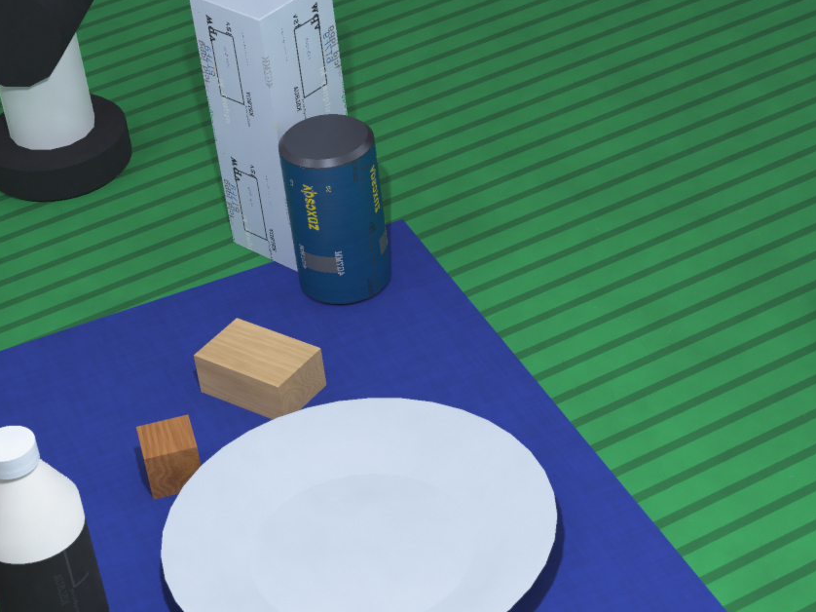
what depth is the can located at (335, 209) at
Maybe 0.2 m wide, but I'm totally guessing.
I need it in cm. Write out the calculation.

Physical size ≈ 6.4 cm
Endpoints: (289, 215), (382, 203)
Size in the image = √((382 − 289)² + (215 − 203)²) = 94 px
Focal length ≈ 2050 px
Distance from the camera = focal length × physical size / size in the image = 2050 × 6.4 / 94 = 139.6 cm
